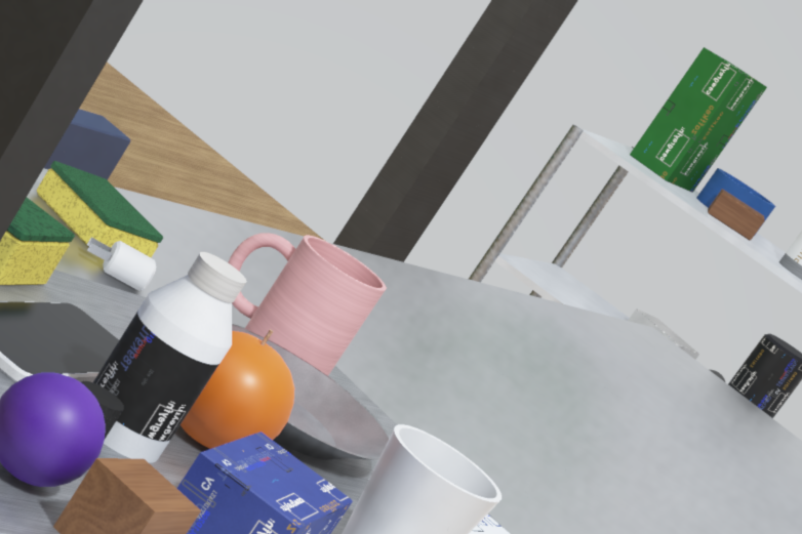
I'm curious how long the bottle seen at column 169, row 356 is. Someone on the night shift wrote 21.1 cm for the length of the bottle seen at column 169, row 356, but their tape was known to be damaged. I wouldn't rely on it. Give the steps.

Distance ≈ 112.8 cm
Endpoints: (109, 446), (226, 262)
Span in pixels = sqrt((226 - 109)^2 + (446 - 262)^2) = 218 px
Focal length ≈ 2060 px
Physical span = distance * span in pixels / focal length = 112.8 * 218 / 2060 = 11.9 cm
